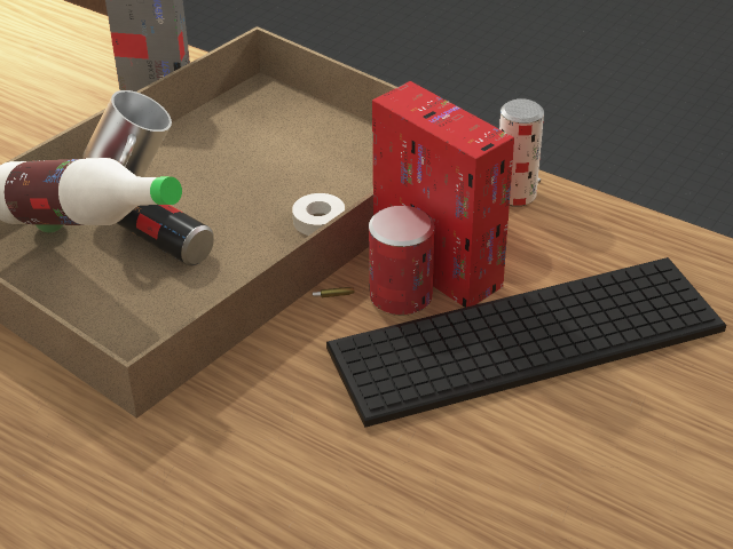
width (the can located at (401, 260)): 0.07 meters
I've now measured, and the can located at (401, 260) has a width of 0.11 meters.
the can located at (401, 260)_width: 0.11 meters
